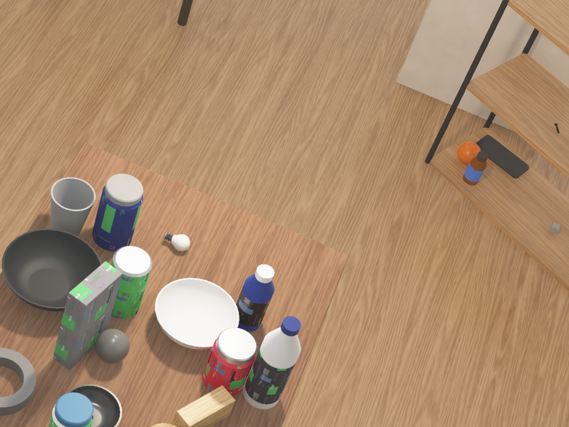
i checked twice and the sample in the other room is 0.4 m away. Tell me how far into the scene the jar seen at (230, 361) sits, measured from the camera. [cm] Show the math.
Actual span ≈ 9.8 cm
Edges: (221, 385), (242, 329)
Span in pixels = sqrt((242 - 221)^2 + (385 - 329)^2) = 60 px
Focal length ≈ 1420 px
Depth = focal length * actual span / span in pixels = 1420 * 9.8 / 60 = 231.9 cm
